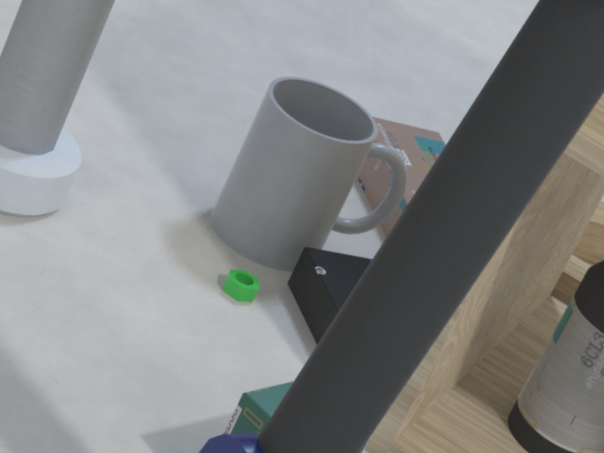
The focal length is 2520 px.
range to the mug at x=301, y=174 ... 1.54 metres
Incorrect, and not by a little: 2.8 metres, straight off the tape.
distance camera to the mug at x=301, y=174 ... 2.8 metres
